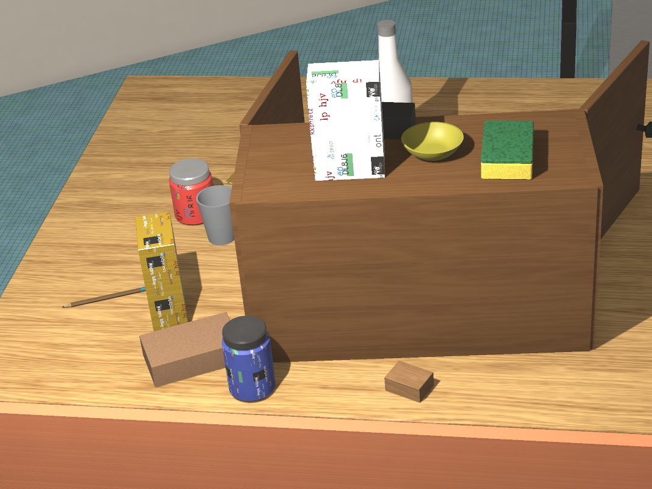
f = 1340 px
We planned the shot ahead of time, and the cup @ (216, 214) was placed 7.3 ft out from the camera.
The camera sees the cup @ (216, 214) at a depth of 7.3 ft.
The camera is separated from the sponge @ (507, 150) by 6.1 ft.
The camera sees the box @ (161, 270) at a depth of 6.6 ft.
